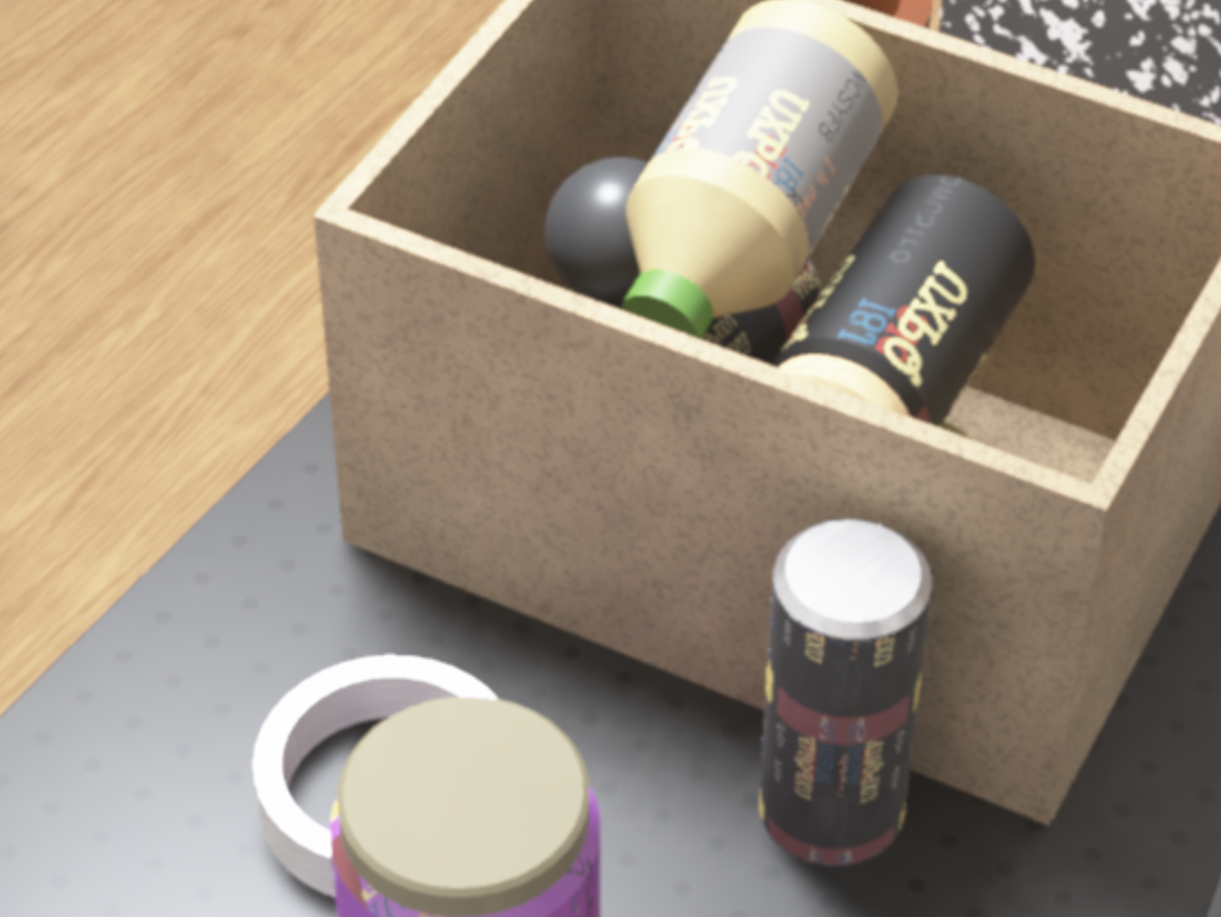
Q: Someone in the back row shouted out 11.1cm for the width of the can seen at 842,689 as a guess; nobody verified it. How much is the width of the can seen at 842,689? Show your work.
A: Depth ≈ 104.5 cm
Opposite edges: (766, 688), (916, 697)
Apparent span = √((916 − 766)² + (697 − 688)²) = 150 px
Focal length ≈ 3070 px
True span = depth × apparent span ÷ focal length = 104.5 × 150 ÷ 3070 = 5.1 cm
